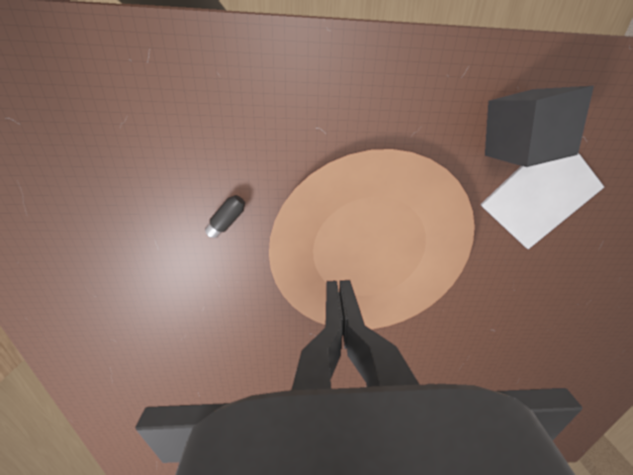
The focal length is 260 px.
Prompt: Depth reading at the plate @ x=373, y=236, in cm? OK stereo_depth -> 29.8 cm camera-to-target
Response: The answer is 29.8 cm.

